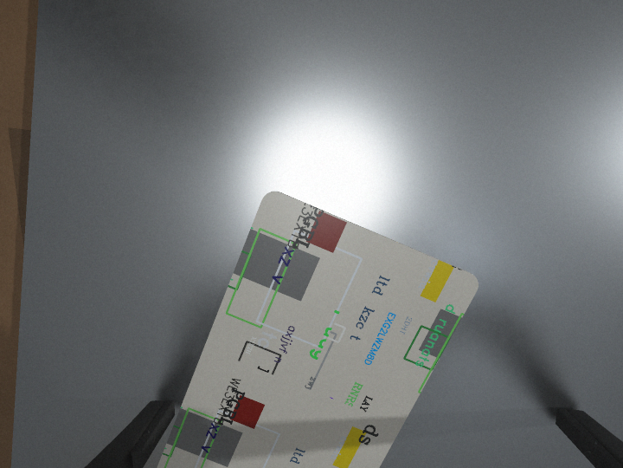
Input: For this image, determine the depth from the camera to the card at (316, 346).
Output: approximately 0.088 m
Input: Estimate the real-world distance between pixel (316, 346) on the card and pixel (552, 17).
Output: approximately 0.087 m
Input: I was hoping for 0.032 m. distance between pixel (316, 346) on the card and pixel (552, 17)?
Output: approximately 0.087 m
